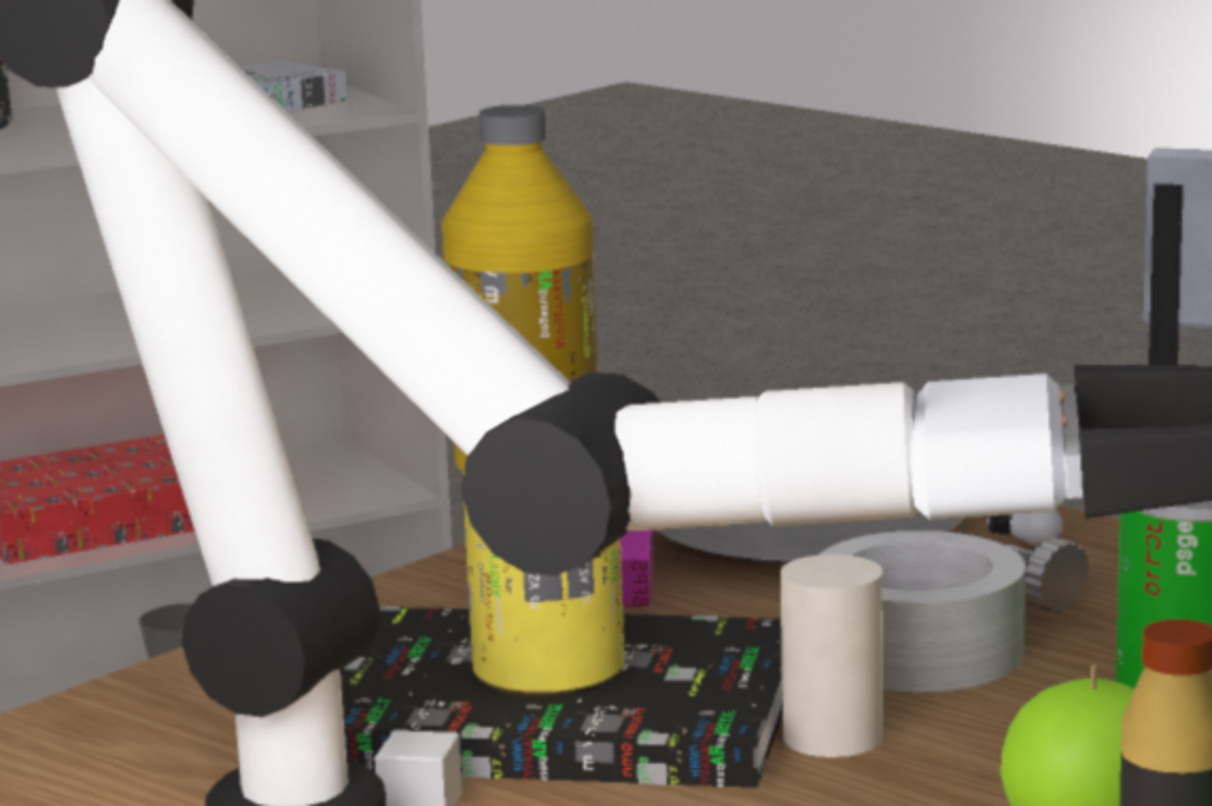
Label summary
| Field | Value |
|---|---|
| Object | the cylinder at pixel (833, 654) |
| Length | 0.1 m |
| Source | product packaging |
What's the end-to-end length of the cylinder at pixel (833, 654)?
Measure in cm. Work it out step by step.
True size = 10.0 cm (given)
There's nothing to calculate: the length is 10.0 cm.
